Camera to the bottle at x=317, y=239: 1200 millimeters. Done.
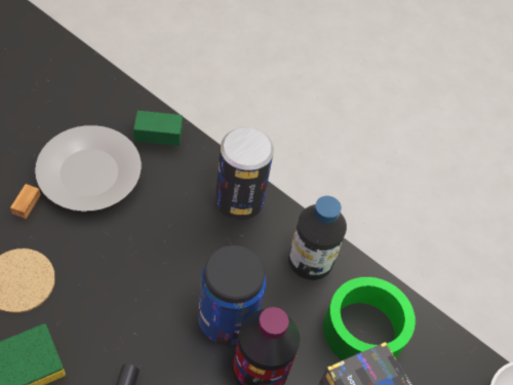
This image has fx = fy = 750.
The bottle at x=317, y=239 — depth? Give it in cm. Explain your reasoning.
Depth = 120.0 cm, as given
So the depth is 120.0 cm.
